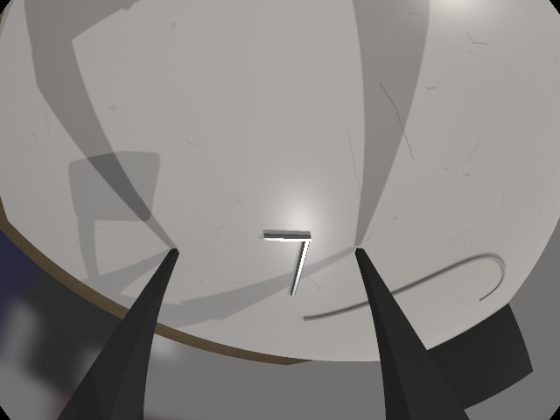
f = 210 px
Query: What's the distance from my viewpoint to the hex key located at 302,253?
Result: Estimated at 0.117 meters.
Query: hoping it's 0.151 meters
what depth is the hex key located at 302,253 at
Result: Looks like 0.117 meters.
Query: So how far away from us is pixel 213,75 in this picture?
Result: 0.06 meters or so.
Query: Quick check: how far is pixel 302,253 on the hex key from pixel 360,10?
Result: roughly 0.117 meters
